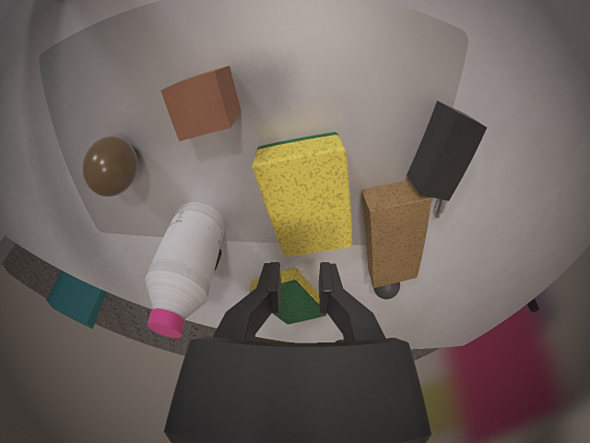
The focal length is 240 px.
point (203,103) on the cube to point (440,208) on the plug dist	9.9 inches
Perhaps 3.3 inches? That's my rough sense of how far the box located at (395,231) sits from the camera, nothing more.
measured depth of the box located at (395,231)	8.8 inches
